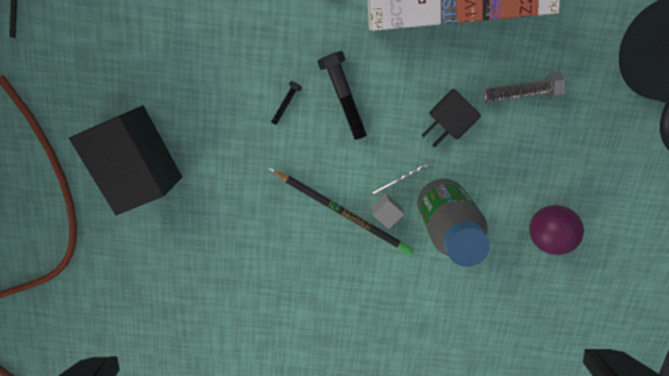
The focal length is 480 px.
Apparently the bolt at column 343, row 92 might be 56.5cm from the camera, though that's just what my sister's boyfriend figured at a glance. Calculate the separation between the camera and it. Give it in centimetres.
37.6 cm

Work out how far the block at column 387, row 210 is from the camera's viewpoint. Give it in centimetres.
40.6 cm

